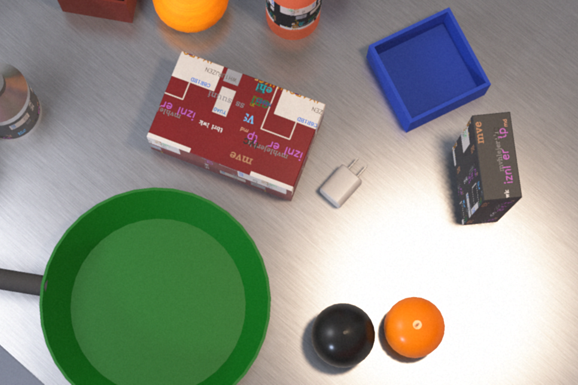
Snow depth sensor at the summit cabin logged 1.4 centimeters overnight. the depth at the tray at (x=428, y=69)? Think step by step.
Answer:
Physical span: about 10.4 cm
Endpoints: (384, 91), (471, 48)
Apparent span = sqrt((471 - 384)^2 + (91 - 48)^2) = 97 px
Focal length: about 1440 px
Depth = focal length * physical span / apparent span = 1440 * 10.4 / 97 = 154.4 cm
